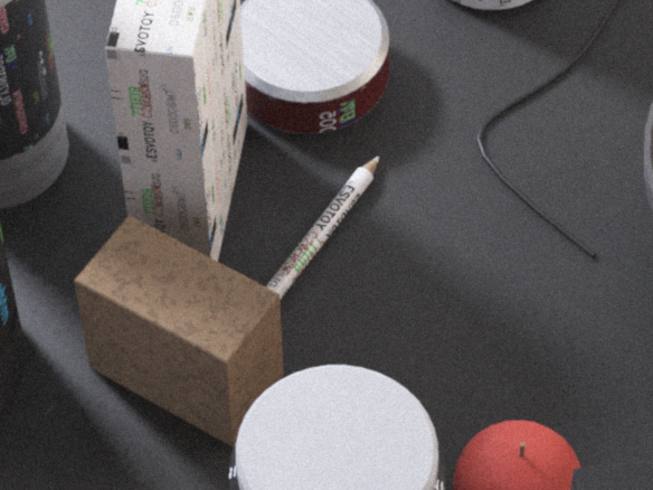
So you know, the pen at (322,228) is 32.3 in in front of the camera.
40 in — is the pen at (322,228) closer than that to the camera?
yes
